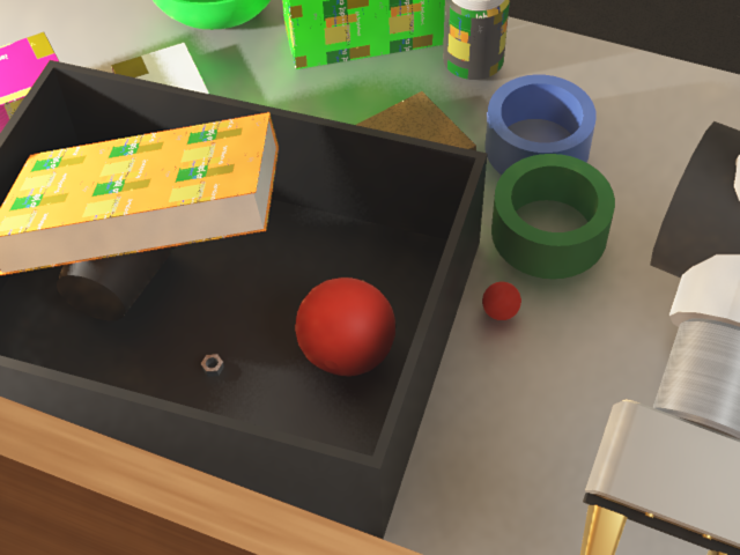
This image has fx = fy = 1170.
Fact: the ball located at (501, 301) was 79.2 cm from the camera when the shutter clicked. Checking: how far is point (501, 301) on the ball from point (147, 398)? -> 25.4 cm.
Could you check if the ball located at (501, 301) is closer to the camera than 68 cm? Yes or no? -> No.
